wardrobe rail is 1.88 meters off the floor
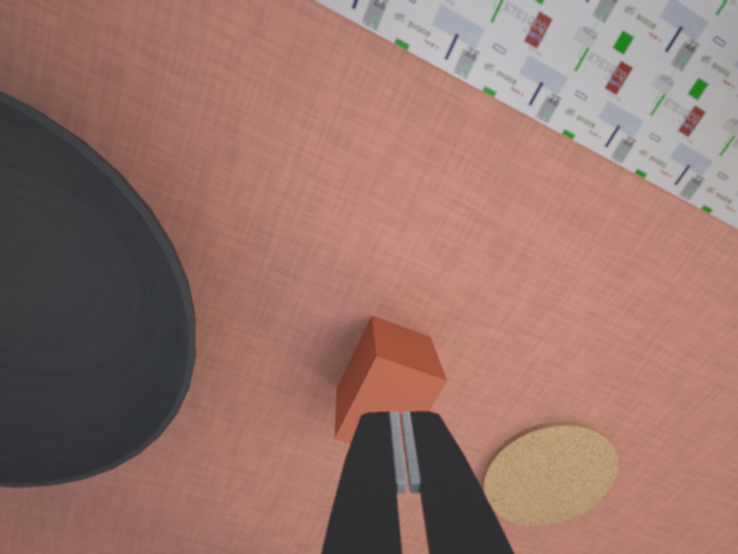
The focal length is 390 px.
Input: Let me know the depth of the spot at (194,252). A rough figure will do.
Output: Approximately 0.2 meters.
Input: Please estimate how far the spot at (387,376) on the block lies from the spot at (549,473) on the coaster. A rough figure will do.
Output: Approximately 0.16 meters.
